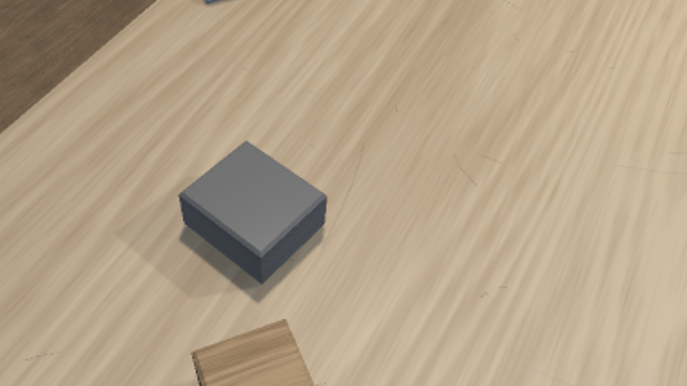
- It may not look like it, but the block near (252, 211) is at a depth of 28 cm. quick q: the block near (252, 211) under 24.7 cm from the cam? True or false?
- false
